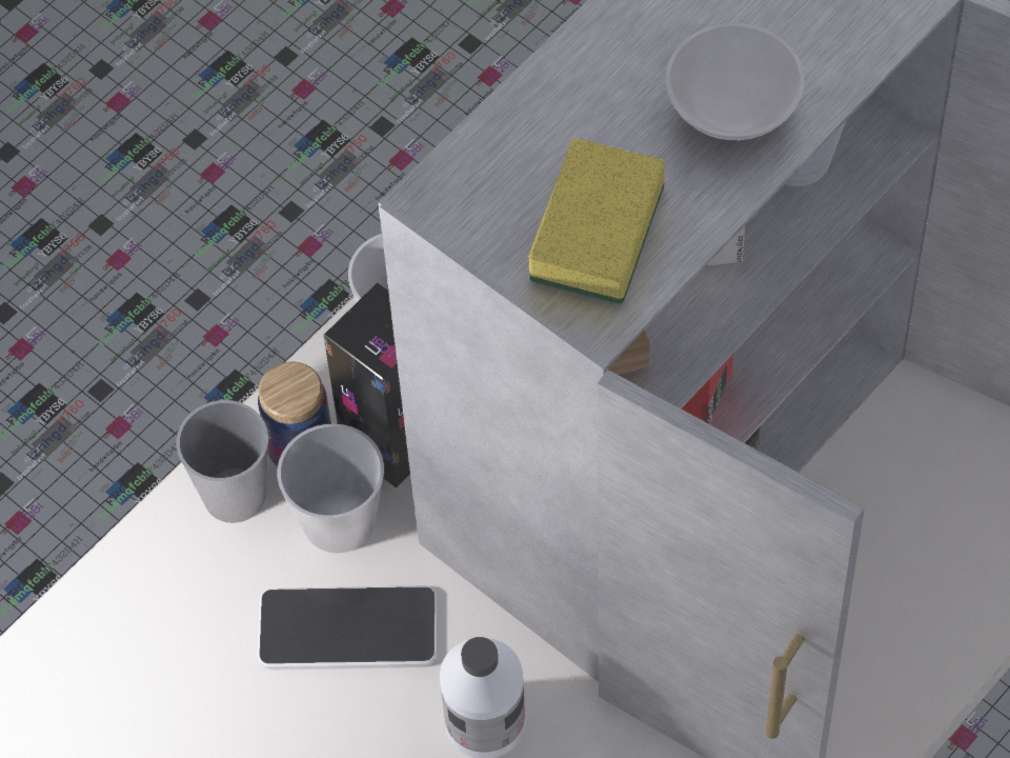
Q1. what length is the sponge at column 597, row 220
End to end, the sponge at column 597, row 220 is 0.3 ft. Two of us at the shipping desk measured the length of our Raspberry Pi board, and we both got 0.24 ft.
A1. 0.3 ft

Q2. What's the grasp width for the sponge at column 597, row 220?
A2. Approx. 0.2 ft

